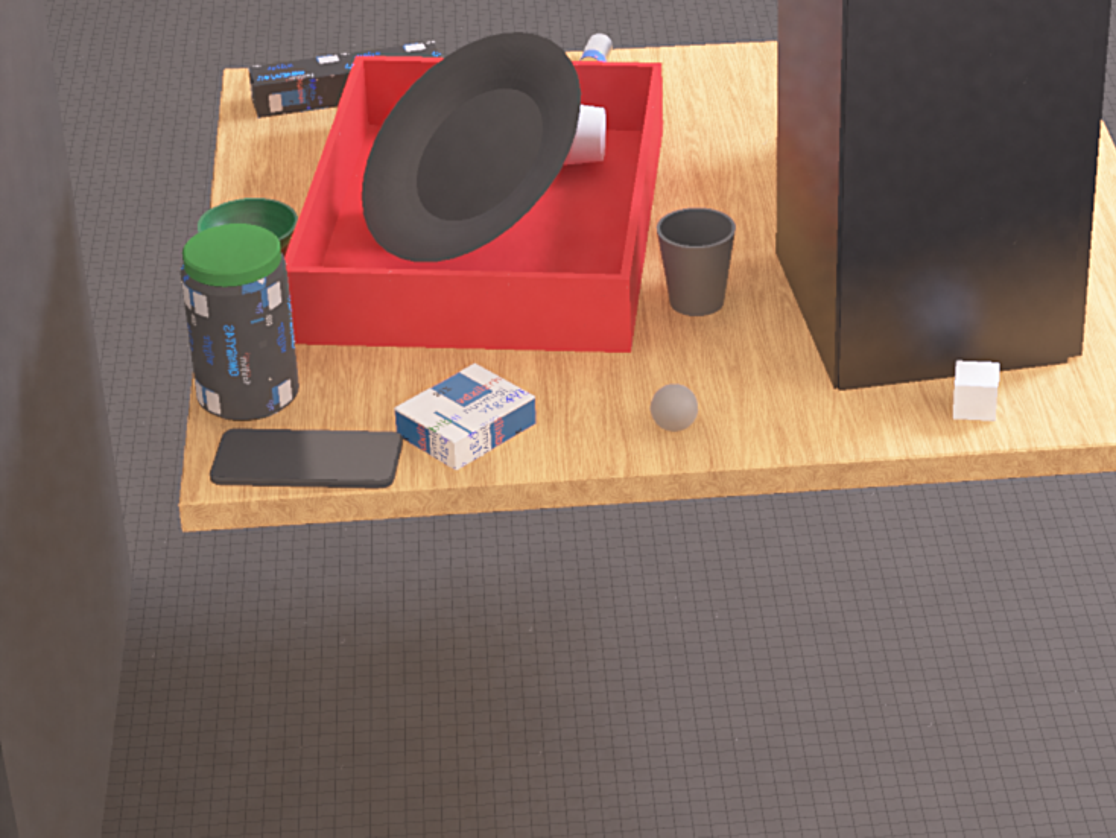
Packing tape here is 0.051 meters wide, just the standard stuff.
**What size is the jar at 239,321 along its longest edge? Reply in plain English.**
The span of the jar at 239,321 along its longest direction is 0.16 meters.

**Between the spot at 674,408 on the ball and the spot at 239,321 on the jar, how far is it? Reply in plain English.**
Going straight from the spot at 239,321 on the jar to the spot at 674,408 on the ball covers 0.36 meters.

